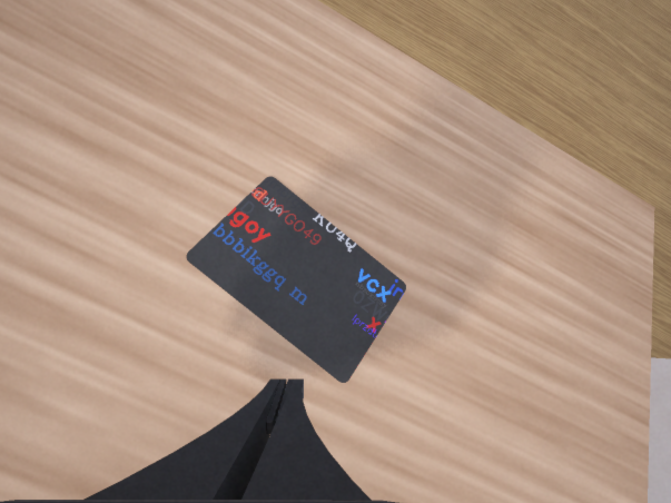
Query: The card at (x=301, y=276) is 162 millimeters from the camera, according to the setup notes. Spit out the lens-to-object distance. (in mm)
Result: 162
